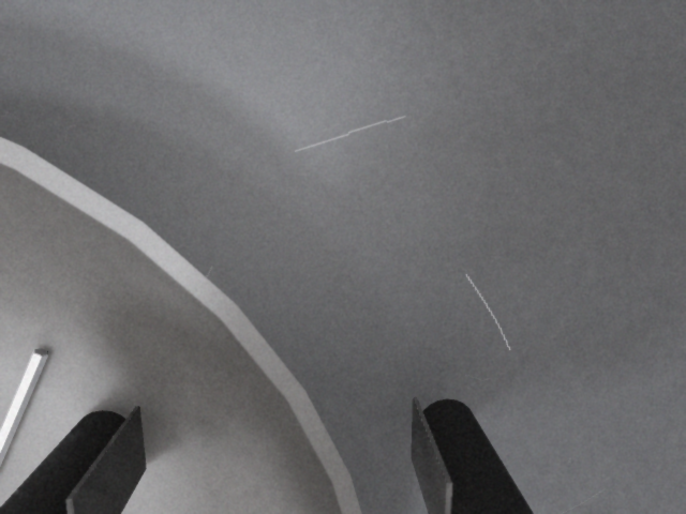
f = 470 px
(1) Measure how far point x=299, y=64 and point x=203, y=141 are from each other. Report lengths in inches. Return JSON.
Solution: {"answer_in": 1}
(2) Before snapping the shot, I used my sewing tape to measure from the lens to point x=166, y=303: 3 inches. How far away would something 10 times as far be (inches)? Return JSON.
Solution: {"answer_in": 30}
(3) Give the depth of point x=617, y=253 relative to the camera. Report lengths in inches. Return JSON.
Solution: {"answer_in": 4.3}
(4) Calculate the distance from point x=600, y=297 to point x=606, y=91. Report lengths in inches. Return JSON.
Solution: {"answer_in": 1.9}
